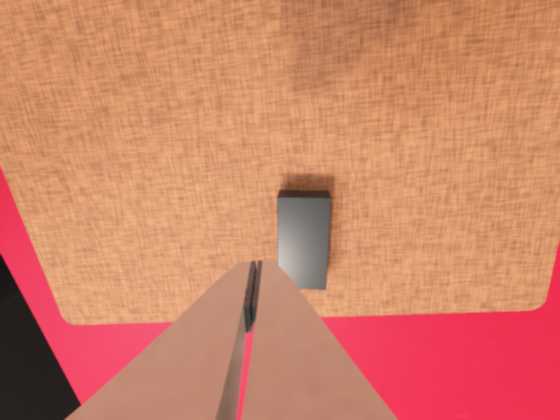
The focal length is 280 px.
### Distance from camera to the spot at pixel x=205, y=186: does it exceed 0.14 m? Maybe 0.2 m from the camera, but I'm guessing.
Yes

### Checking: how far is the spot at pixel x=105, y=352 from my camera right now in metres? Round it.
0.29

